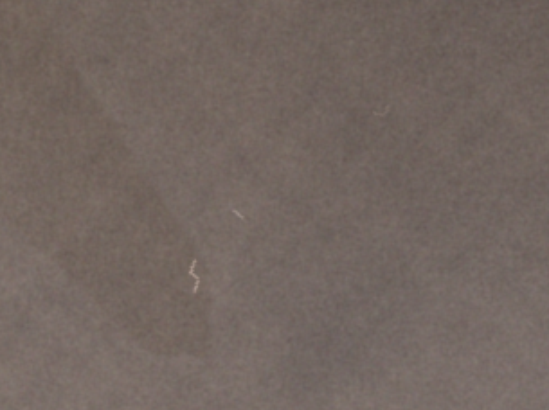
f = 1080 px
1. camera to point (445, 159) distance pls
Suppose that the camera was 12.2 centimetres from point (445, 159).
12.2 centimetres.
